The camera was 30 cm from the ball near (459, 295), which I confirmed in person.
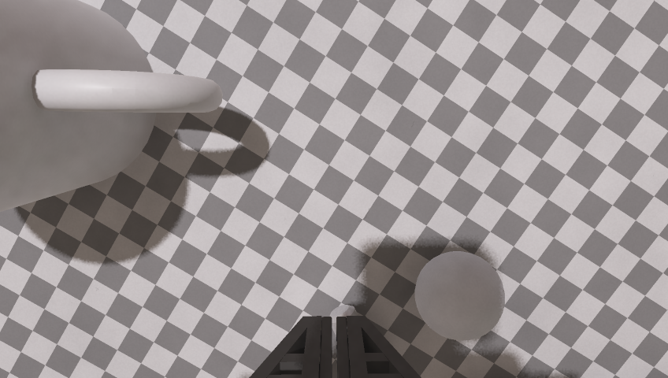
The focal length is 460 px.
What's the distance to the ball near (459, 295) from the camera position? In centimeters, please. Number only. 30
